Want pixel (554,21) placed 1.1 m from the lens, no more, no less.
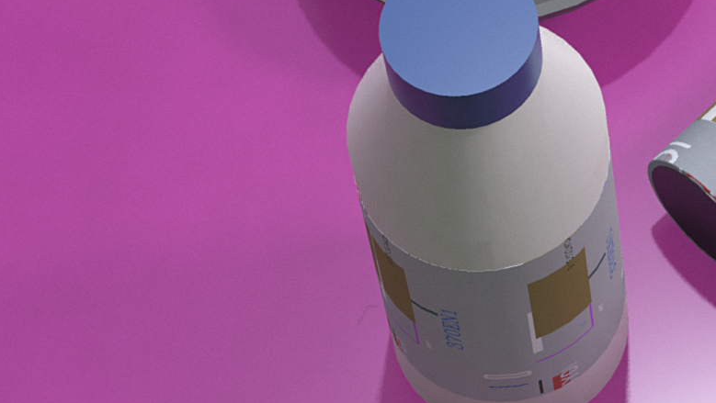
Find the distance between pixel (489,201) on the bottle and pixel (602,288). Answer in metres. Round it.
0.06 m
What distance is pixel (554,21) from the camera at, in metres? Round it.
0.9 m
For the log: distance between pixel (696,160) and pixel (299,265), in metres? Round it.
0.09 m
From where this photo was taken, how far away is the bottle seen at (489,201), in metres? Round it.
0.77 m
